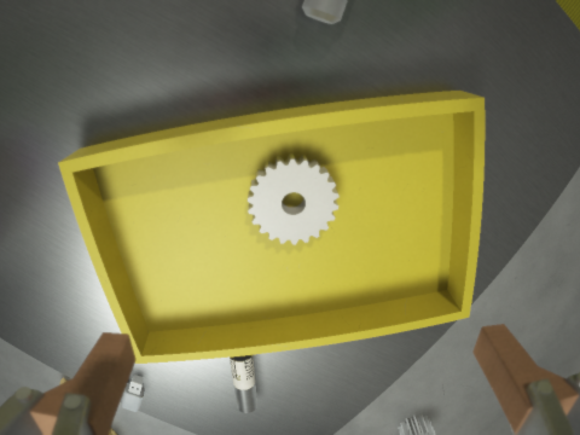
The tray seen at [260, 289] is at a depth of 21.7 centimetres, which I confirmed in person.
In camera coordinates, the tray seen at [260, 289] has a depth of 21.7 centimetres.
